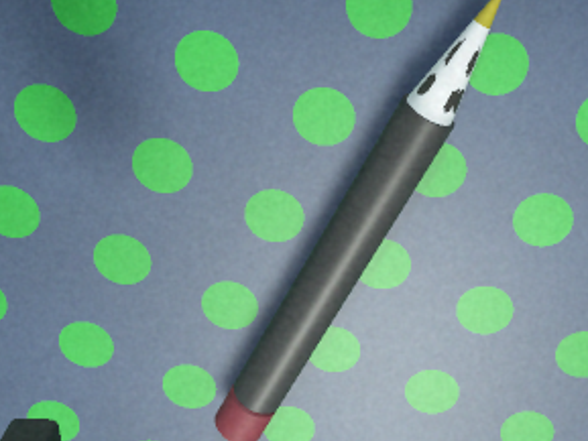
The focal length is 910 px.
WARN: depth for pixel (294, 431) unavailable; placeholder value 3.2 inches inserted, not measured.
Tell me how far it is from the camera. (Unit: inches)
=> 6.8 inches.
